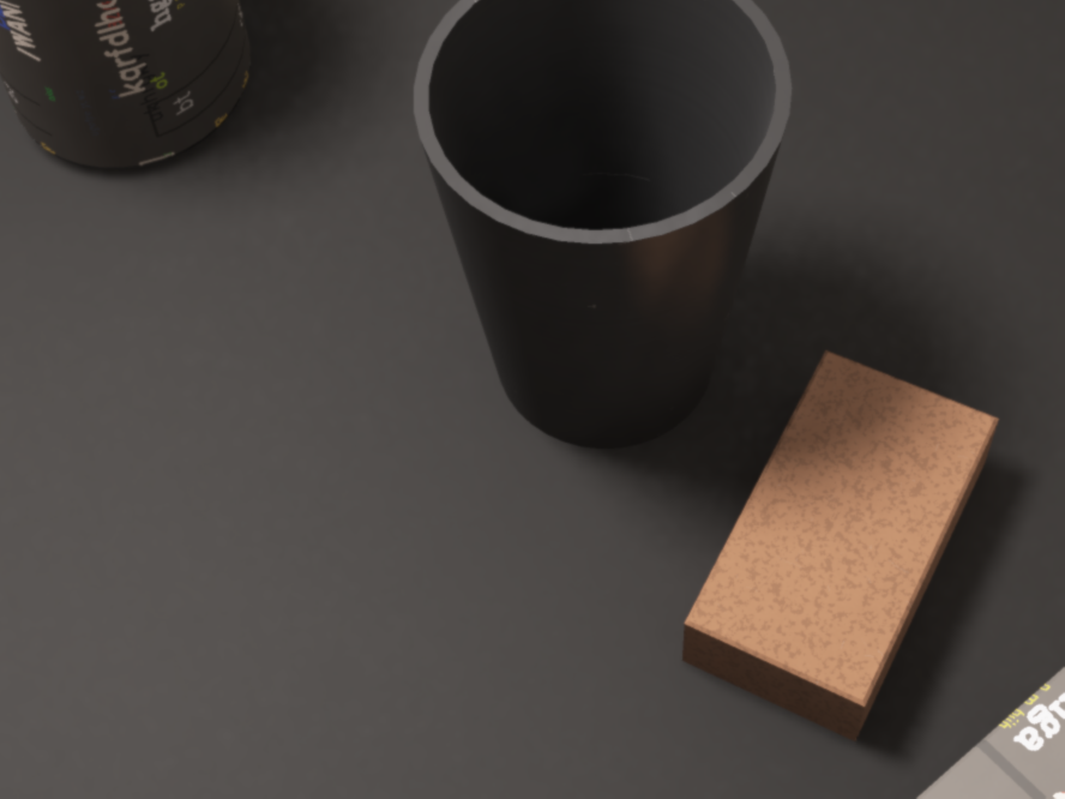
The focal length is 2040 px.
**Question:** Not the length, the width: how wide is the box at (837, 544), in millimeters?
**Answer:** 41

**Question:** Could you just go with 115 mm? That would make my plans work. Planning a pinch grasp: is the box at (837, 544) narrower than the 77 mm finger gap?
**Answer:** Yep

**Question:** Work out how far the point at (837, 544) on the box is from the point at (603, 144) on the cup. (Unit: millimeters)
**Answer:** 104

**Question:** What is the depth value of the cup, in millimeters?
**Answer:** 466

